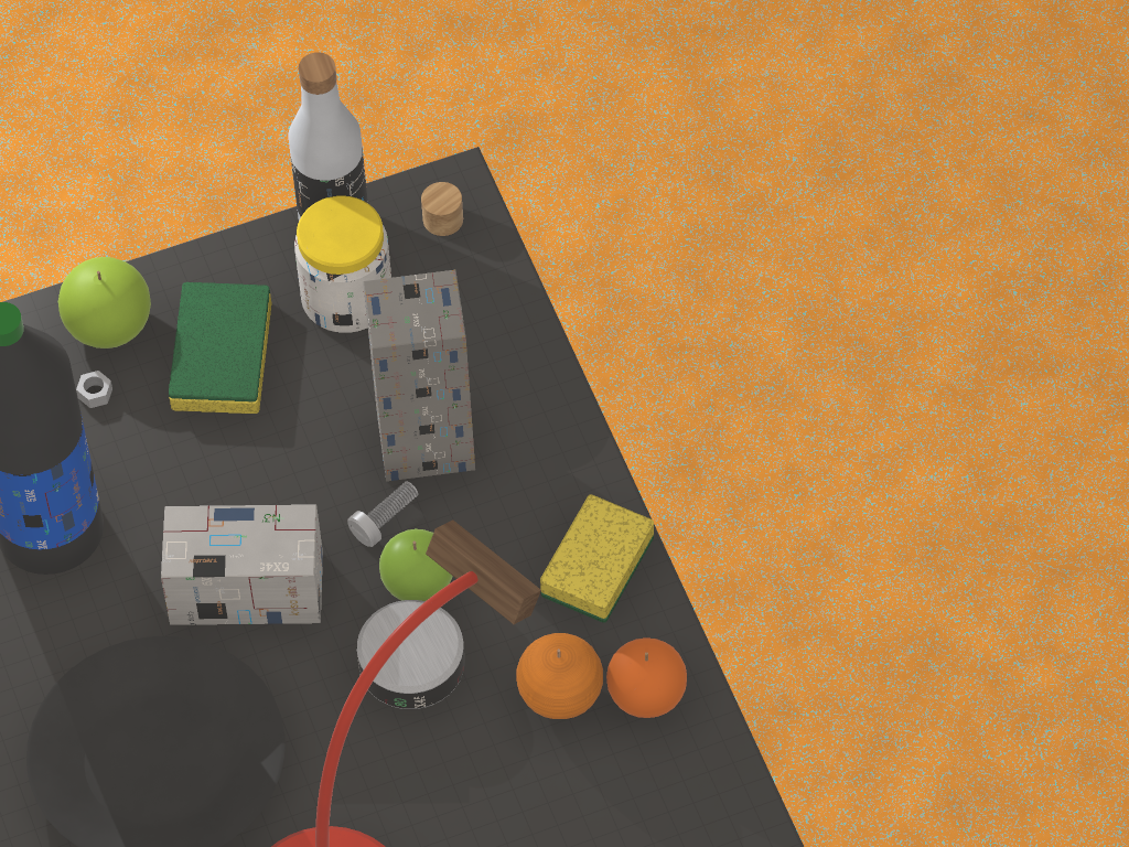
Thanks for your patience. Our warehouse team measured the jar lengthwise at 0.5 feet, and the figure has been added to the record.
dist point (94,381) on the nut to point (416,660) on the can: 1.7 feet
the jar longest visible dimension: 0.5 feet
